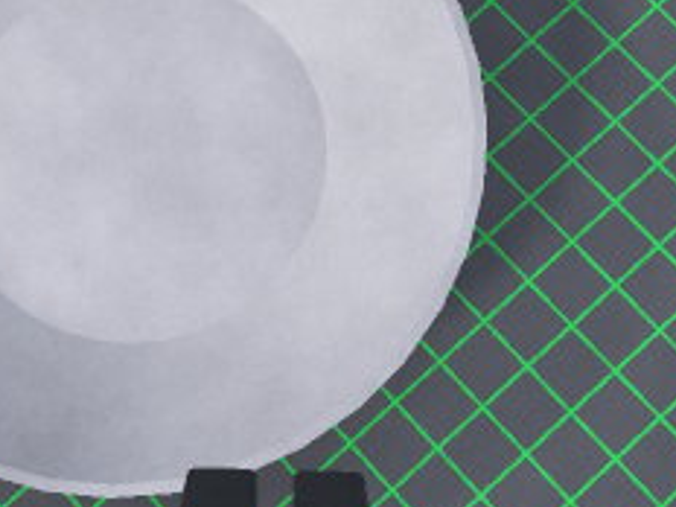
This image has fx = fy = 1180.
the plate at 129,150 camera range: 31.1 cm
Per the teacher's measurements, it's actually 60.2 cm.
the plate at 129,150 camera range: 60.2 cm
